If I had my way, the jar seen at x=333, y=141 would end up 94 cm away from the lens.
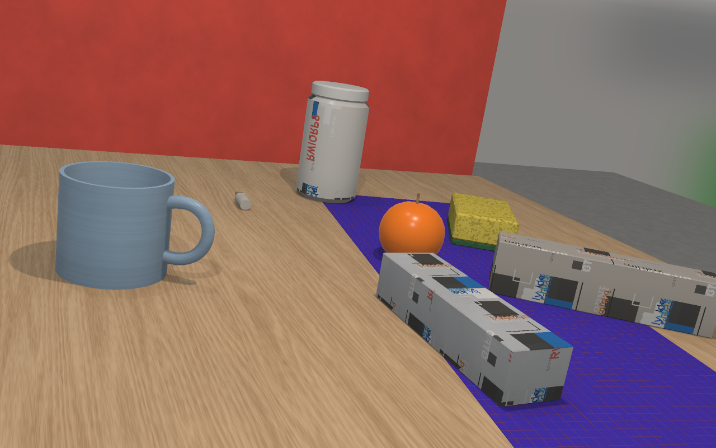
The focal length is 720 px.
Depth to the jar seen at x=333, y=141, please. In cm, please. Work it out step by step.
Physical size ≈ 7.2 cm
Edge pixels: (302, 138), (362, 146)
Size in the image = √((362 - 302)² + (146 - 138)²) = 61 px
Distance = focal length · physical size / size in the image = 720 · 7.2 / 61 = 85.0 cm
